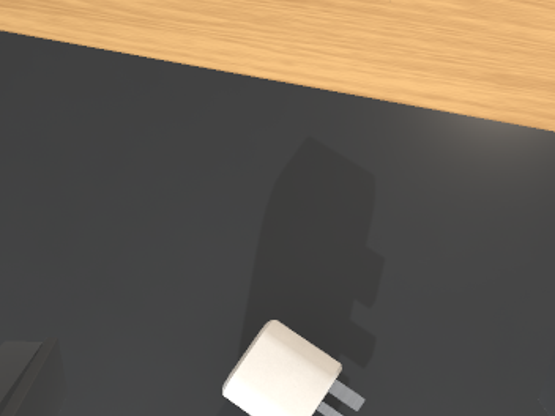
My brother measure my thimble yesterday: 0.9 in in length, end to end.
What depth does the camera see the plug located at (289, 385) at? approximately 8.7 in
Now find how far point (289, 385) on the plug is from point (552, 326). approximately 5.2 in
